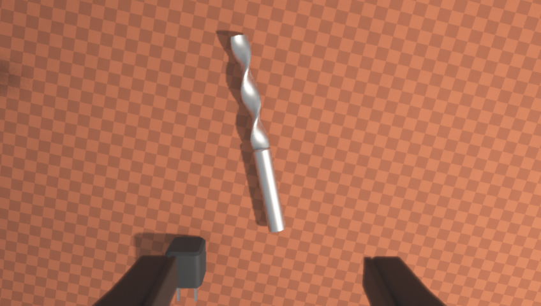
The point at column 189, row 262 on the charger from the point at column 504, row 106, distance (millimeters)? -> 242 mm
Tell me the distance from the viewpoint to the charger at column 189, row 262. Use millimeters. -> 272 mm
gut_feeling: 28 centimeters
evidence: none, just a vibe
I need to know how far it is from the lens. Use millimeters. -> 272 mm
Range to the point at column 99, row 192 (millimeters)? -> 290 mm
